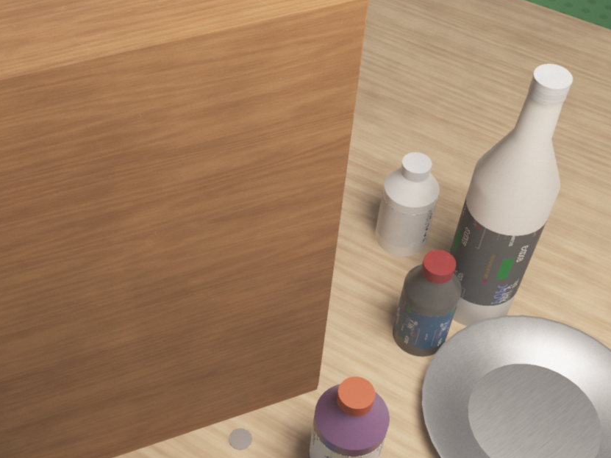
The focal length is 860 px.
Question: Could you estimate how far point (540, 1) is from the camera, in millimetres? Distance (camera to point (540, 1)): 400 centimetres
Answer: 4000 millimeters.

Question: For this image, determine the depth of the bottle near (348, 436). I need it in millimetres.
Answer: 978 millimeters.

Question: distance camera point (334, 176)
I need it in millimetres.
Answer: 844 millimeters.

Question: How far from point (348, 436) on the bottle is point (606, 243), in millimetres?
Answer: 611 millimeters.

